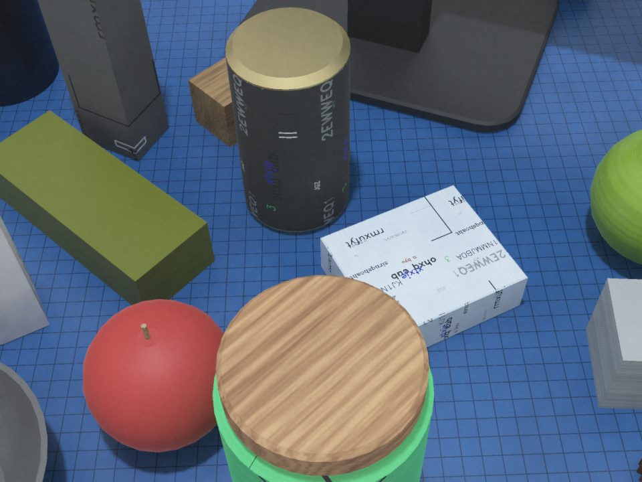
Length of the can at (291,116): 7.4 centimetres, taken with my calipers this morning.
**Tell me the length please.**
7.4 centimetres

